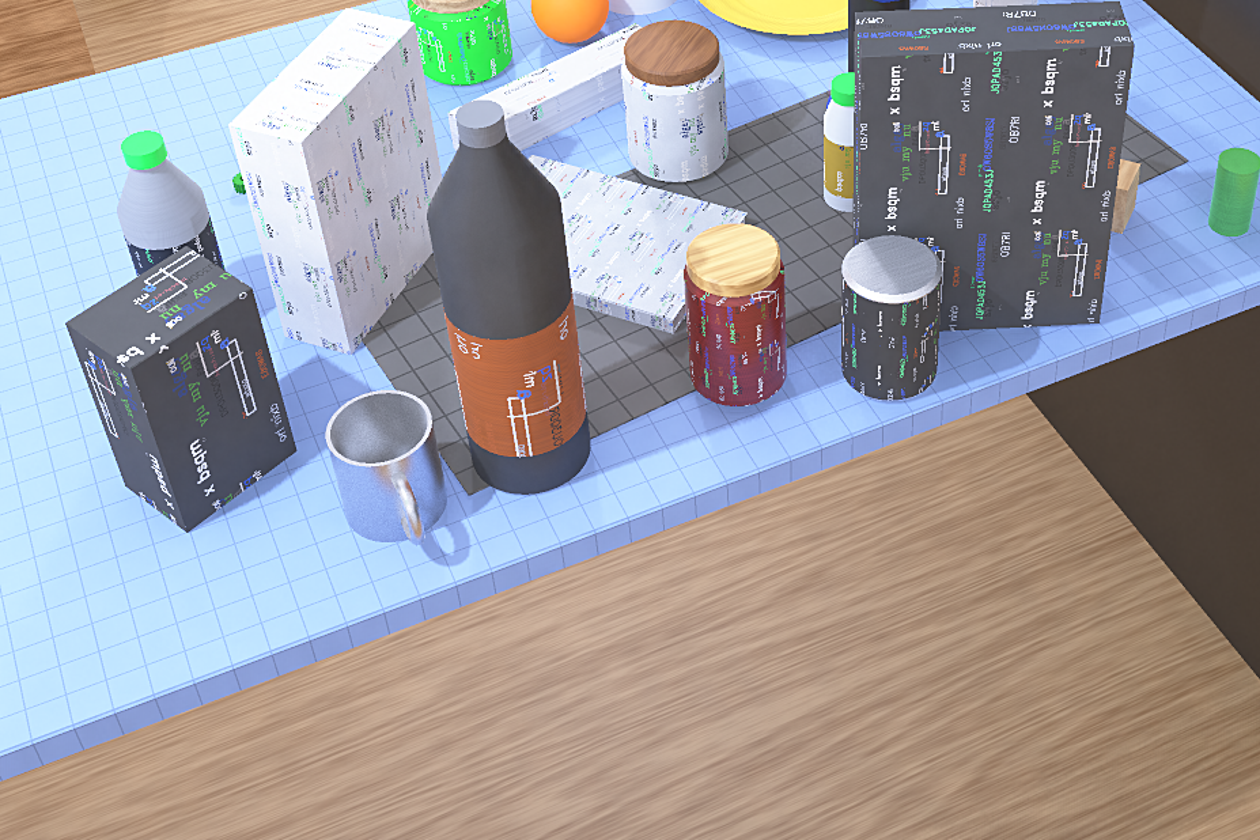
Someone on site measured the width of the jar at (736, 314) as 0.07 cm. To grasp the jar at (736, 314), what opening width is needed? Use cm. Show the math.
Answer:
0.07 cm can't be right, so I'll go by the picture.
Depth ~ 136.0 cm
Endpoints: (687, 315), (785, 313)
Apparent size = sqrt((785 - 687)**2 + (315 - 313)**2) = 98 px
Focal length ~ 1860 px
Physical size = depth * apparent size / focal length = 136.0 * 98 / 1860 = 7.2 cm
